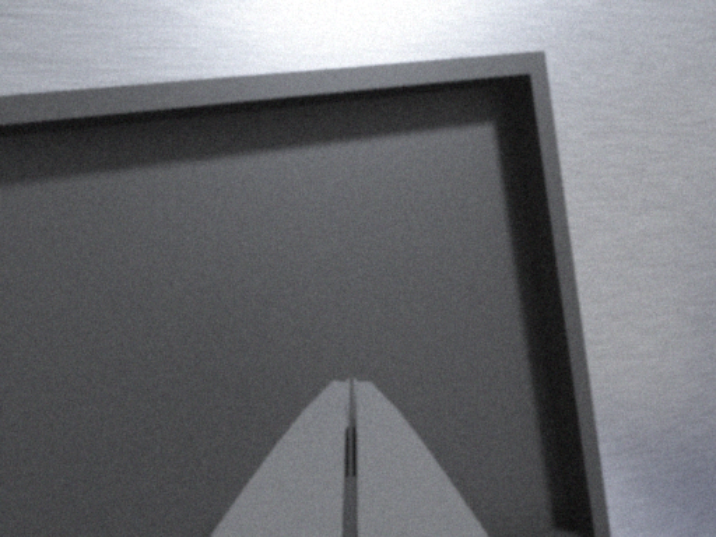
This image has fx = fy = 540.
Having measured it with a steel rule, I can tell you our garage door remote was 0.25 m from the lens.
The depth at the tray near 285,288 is 0.18 m.
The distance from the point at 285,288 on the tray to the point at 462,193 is 0.07 m.
